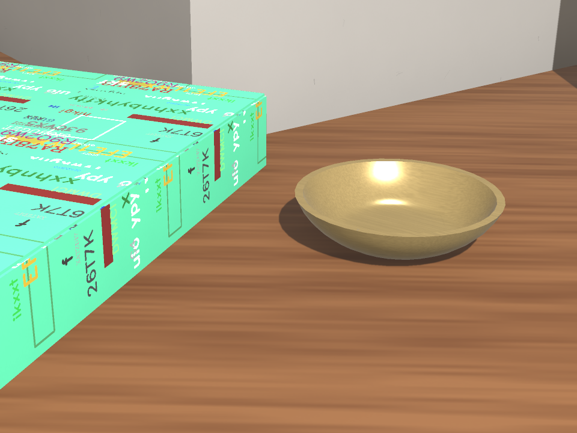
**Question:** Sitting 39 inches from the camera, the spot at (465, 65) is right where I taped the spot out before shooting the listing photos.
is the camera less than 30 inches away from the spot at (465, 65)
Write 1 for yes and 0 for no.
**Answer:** 0

